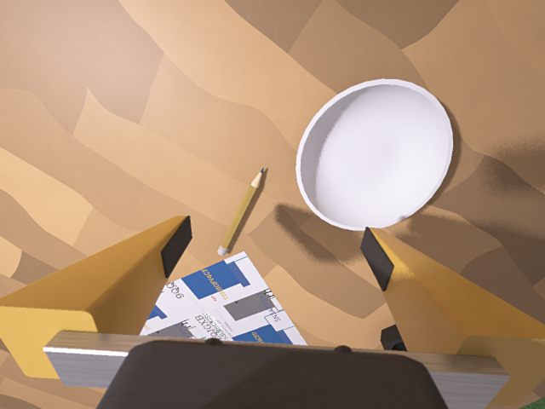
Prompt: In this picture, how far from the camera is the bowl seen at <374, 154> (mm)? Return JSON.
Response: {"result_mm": 189}

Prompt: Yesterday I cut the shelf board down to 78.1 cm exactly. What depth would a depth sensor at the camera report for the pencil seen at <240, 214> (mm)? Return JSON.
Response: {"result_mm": 209}

